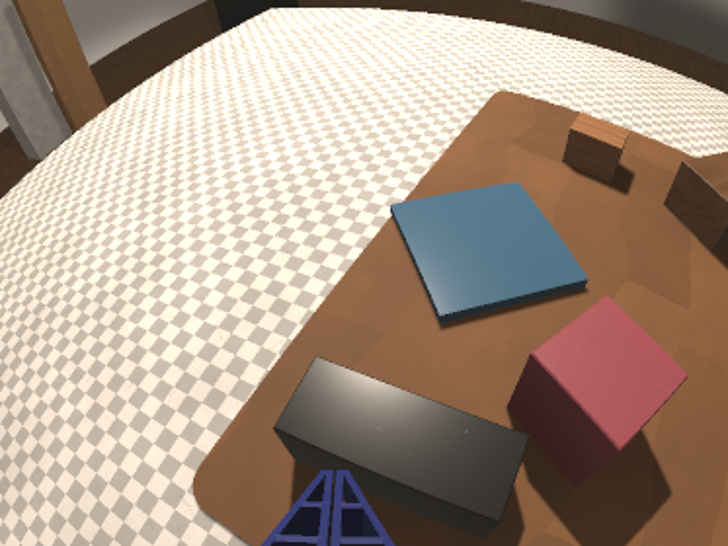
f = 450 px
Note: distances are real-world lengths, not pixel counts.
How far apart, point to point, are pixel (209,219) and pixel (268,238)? 5.2 centimeters.
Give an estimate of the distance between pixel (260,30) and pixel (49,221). 41.8 centimeters.
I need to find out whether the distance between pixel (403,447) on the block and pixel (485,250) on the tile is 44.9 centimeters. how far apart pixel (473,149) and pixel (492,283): 13.6 centimeters.
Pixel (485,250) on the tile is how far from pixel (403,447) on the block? 13.2 centimeters.
